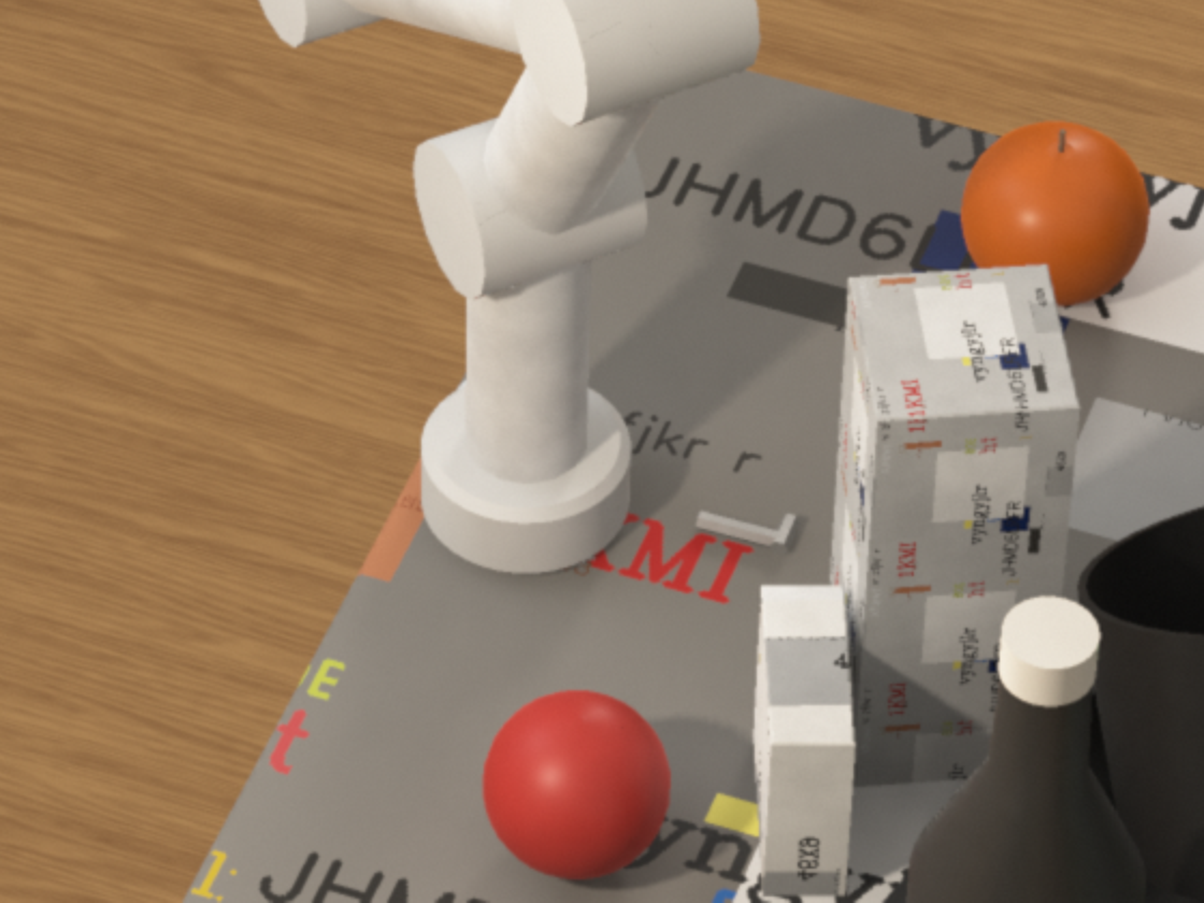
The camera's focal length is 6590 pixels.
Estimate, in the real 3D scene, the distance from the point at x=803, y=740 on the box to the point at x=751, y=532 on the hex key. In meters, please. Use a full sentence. A string stretched from the point at x=803, y=740 on the box to the point at x=751, y=532 on the hex key would measure 0.19 metres.
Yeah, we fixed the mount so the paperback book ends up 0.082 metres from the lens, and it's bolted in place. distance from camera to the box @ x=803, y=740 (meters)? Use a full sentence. The depth of the box @ x=803, y=740 is 2.28 metres.
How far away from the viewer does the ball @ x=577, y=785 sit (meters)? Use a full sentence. The z-distance from the camera to the ball @ x=577, y=785 is 2.3 metres.
